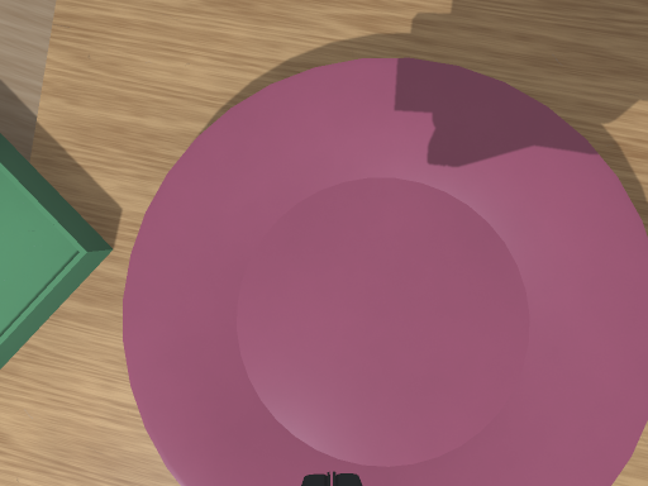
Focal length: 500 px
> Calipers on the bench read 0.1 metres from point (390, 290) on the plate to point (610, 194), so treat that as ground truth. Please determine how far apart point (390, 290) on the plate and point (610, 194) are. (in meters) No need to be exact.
0.1 metres
